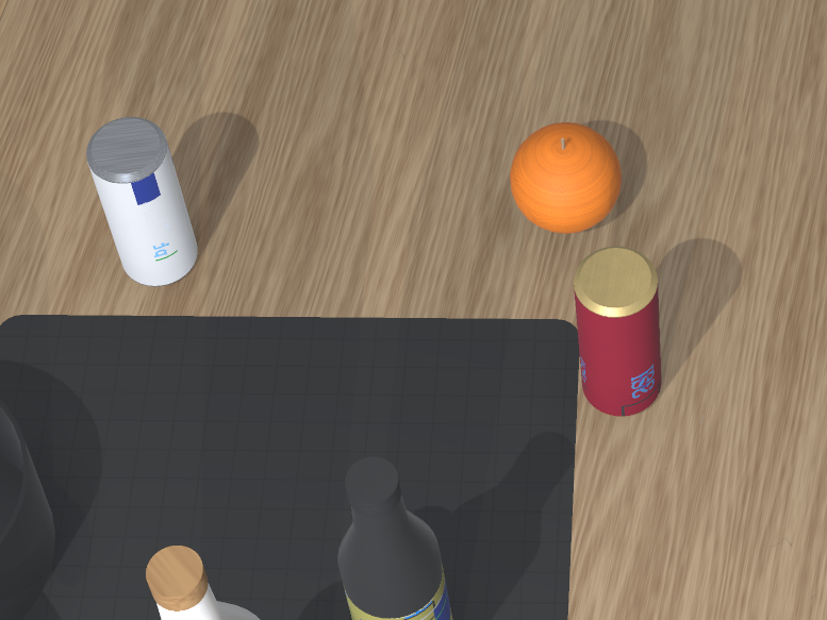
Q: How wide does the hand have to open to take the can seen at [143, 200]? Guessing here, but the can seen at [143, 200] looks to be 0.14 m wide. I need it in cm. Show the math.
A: Distance from the camera ≈ 180.3 cm
Endpoints: (106, 214), (179, 189)
Size in pixels = sqrt((179 - 106)^2 + (214 - 189)^2) = 77 px
Focal length ≈ 2720 px
Physical size = distance from the camera * size in pixels / focal length = 180.3 * 77 / 2720 = 5.1 cm
